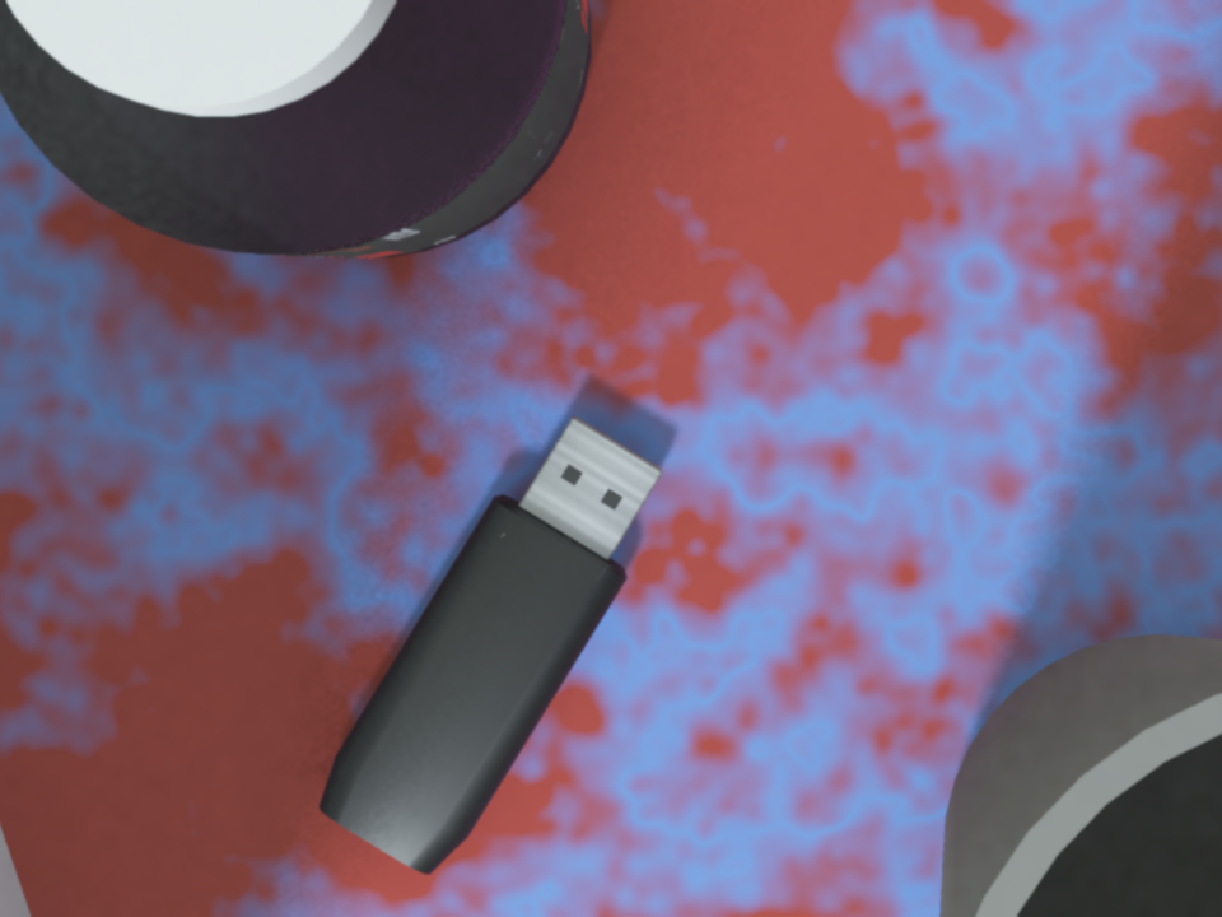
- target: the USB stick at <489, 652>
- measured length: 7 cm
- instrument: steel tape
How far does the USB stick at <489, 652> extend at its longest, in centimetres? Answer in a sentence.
I'll go with the given 7 centimetres.
